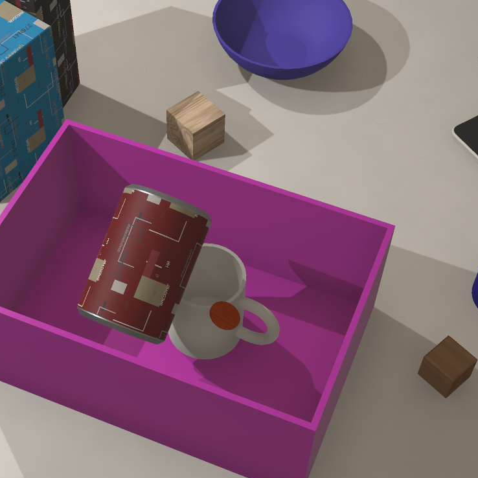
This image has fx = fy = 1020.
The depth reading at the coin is 32 in.
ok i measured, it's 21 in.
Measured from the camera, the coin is 21 in away.
